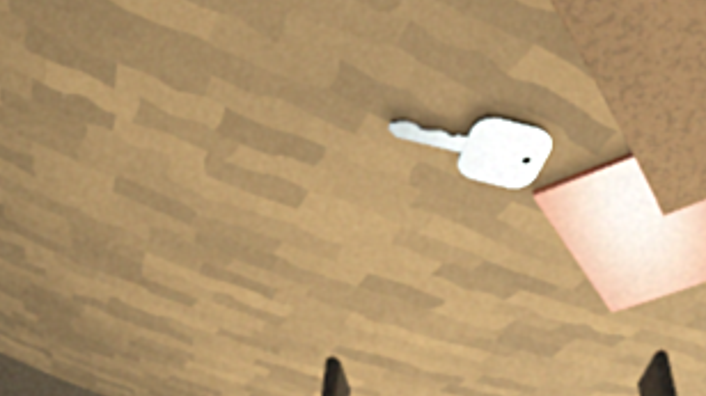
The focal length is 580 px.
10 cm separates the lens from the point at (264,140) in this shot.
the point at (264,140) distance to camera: 10 cm
